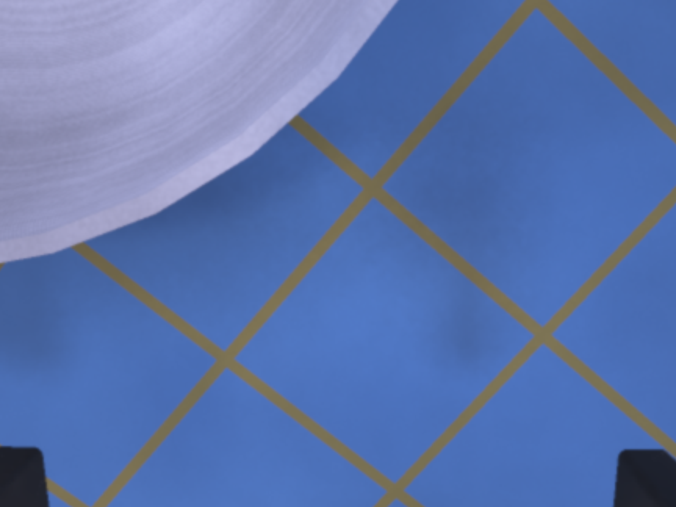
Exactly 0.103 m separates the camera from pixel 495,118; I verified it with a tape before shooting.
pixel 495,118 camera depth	0.103 m
